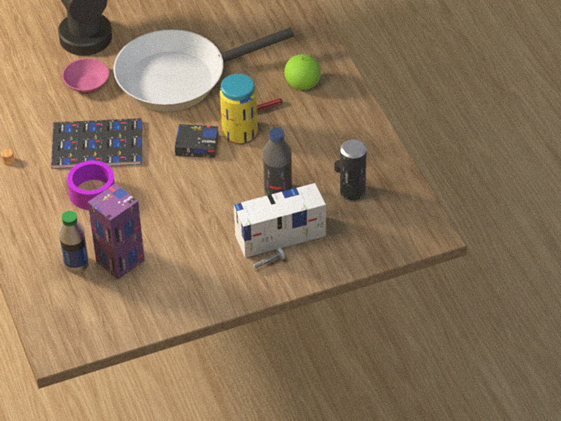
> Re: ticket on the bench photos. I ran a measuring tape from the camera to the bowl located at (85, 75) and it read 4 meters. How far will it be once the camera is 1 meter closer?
3 meters
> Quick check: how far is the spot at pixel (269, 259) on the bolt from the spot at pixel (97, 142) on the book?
About 0.5 meters
